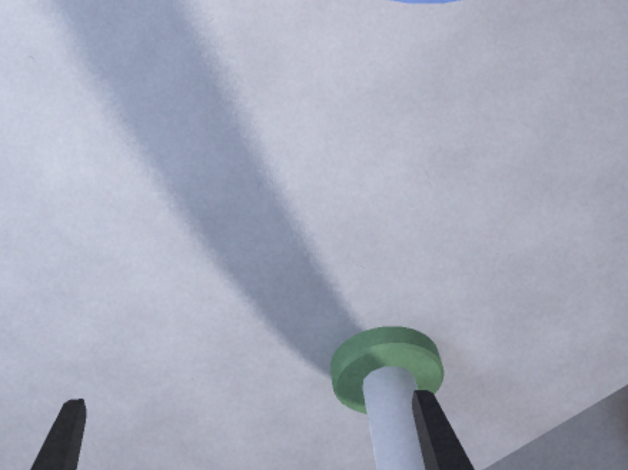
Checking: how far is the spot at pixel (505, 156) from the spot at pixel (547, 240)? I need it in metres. Approximately 0.09 m
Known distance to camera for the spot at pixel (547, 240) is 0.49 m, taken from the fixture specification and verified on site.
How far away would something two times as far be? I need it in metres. 0.98 m
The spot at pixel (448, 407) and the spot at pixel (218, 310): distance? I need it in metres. Approximately 0.24 m
